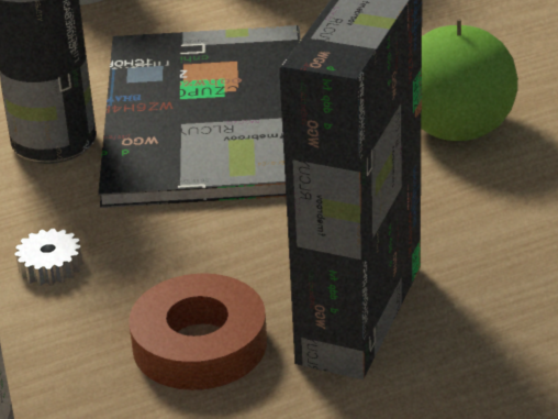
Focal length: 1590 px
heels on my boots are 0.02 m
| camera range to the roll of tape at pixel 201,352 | 0.789 m |
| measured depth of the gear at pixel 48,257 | 0.869 m |
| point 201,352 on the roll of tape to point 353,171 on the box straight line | 0.133 m |
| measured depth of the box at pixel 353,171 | 0.725 m |
